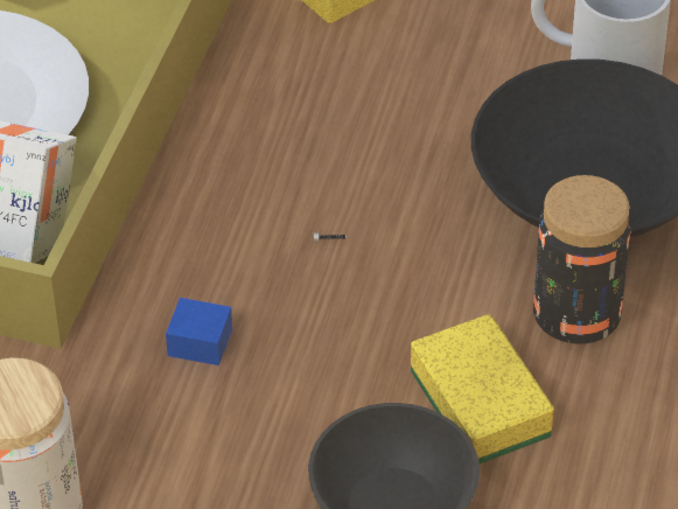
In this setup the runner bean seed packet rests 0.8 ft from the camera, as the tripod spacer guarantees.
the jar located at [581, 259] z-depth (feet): 6
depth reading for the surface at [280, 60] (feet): 7
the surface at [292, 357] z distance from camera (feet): 6
